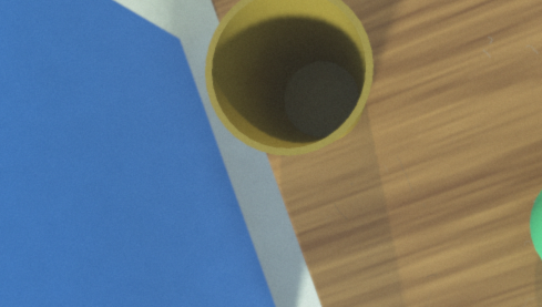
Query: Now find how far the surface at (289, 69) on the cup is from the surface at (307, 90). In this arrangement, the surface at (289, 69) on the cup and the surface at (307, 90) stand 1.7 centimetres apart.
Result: 1.7 centimetres
